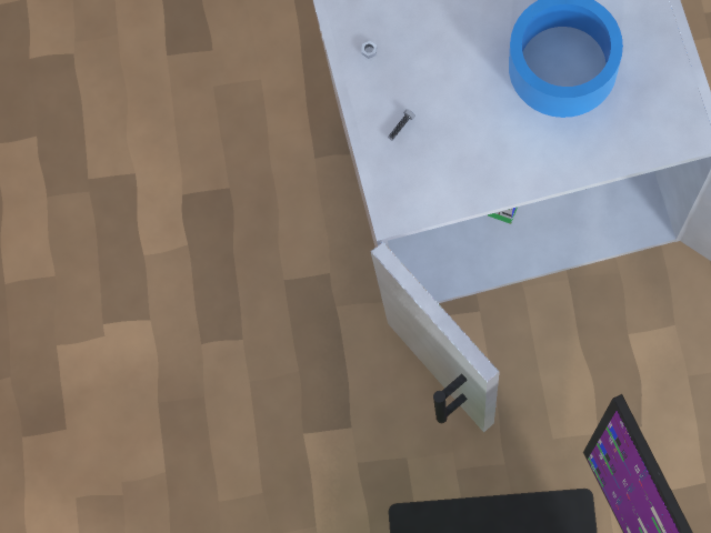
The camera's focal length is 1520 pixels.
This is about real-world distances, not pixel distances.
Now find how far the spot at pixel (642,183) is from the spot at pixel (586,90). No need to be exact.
1 foot
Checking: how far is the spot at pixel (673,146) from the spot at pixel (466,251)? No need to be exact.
1 foot
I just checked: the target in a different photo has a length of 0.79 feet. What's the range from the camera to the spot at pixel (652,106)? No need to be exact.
4 feet
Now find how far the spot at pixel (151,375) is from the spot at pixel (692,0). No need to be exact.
2 feet
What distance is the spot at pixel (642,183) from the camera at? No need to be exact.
5 feet
